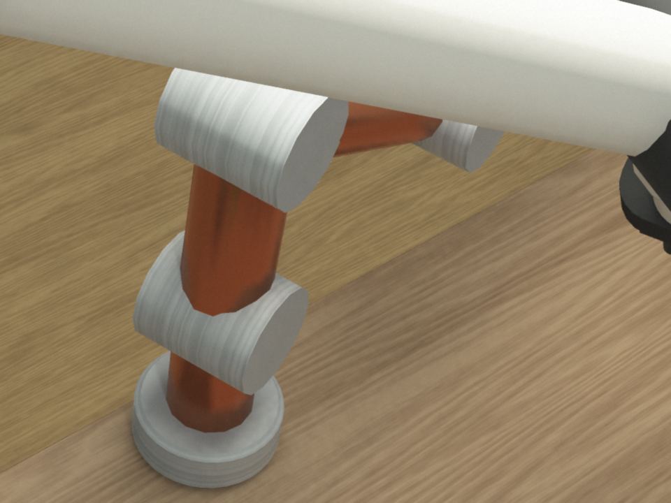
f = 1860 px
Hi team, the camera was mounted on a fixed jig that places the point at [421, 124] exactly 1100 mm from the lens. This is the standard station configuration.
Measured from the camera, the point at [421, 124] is 1100 mm away.
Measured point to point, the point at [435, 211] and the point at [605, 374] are 1063 mm apart.
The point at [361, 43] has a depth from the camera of 742 mm.
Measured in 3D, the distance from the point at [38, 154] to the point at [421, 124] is 1303 mm.
